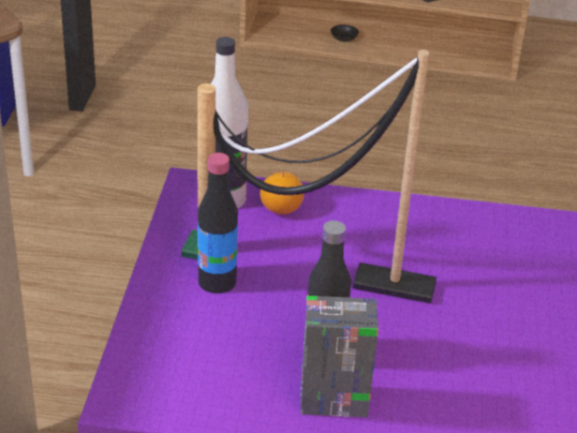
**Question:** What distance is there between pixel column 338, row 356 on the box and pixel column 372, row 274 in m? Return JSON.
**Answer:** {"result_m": 0.31}

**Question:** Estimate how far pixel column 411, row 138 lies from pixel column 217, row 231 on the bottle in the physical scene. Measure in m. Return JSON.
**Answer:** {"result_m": 0.32}

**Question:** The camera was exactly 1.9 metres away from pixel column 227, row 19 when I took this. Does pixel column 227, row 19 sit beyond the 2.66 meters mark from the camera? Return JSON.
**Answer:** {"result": false}

